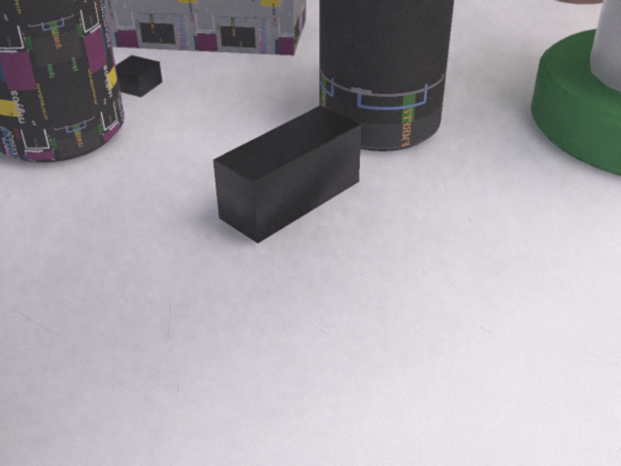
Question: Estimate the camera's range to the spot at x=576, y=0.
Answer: That's 0.618 meters.

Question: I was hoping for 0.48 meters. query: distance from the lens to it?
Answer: Somewhere near 0.618 meters.

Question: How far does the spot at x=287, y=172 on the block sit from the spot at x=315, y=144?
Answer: Around 0.023 meters, point to point.

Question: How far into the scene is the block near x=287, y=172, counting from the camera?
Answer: 0.374 meters from the camera.

